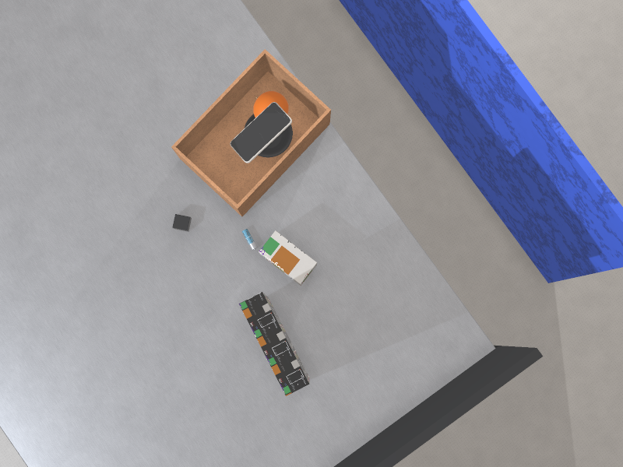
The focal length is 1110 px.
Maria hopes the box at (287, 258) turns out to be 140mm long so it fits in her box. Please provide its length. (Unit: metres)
0.12 m or so.

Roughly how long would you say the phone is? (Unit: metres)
Roughly 0.14 m at its longest.

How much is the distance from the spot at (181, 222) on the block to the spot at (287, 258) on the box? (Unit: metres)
That's roughly 0.26 m.

